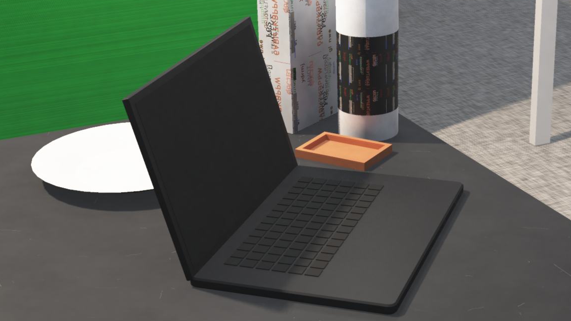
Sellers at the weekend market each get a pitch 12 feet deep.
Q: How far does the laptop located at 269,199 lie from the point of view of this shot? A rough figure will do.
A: 5 feet
